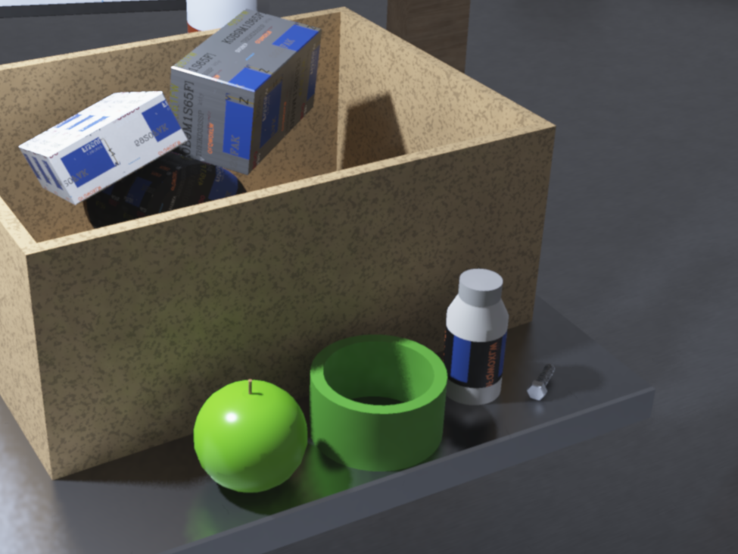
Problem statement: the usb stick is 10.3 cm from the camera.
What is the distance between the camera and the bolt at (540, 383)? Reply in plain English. Relative to the camera, the bolt at (540, 383) sits at a depth of 90.5 cm.
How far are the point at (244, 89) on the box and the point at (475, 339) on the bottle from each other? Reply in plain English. Taking depth into account, the point at (244, 89) on the box and the point at (475, 339) on the bottle are 24.7 cm apart.
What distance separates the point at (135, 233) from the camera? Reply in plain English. Seen from the camera, the point at (135, 233) lies at a depth of 75.9 cm.
